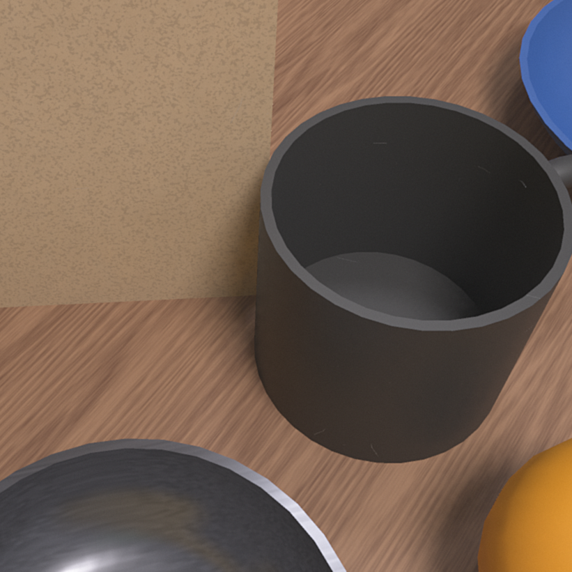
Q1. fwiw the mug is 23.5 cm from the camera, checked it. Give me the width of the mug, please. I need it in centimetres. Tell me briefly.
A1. 6.4 cm wide.

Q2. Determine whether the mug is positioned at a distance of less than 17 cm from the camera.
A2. no

